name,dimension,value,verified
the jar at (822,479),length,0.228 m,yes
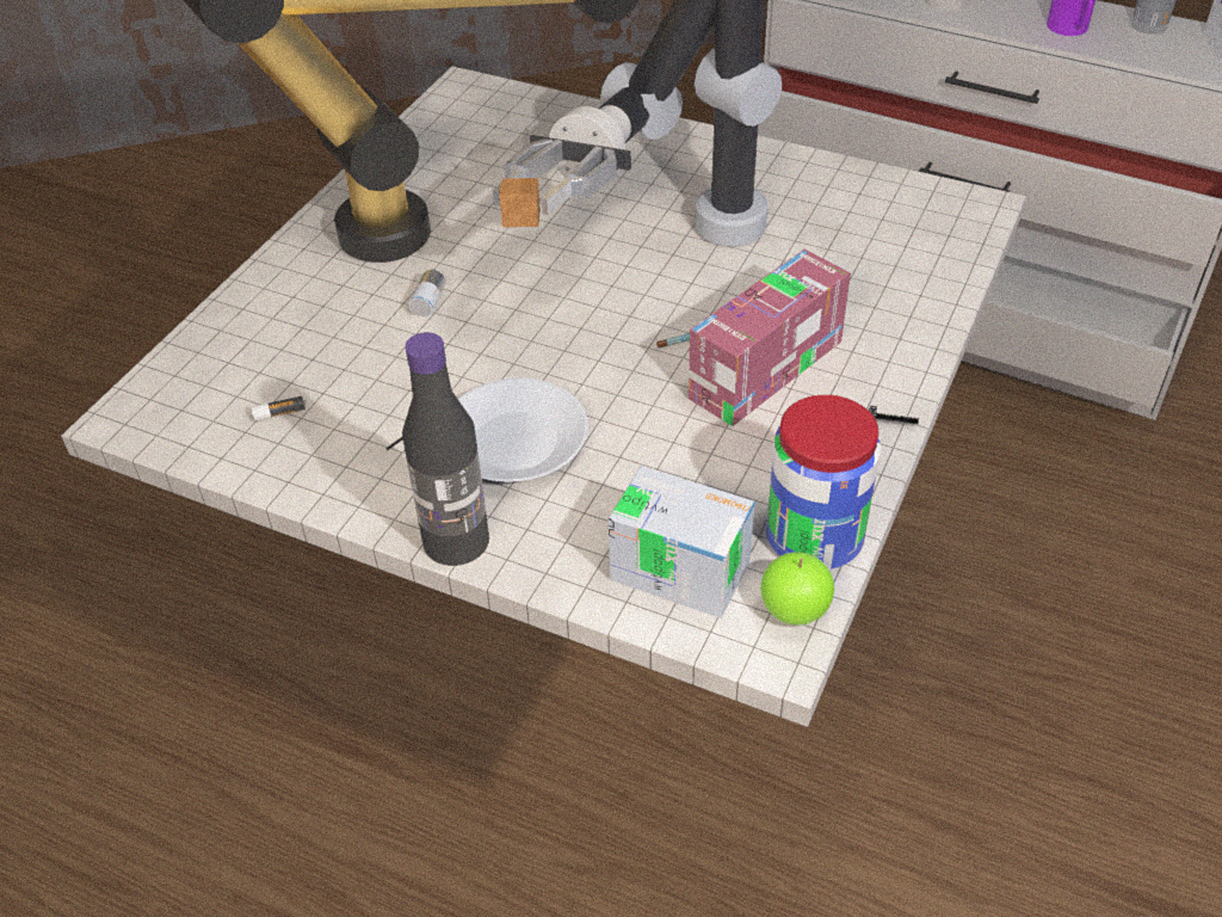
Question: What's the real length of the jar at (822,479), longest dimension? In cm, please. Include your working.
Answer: Real span: about 22.8 cm (given)
There's nothing to calculate: the length is 22.8 cm.
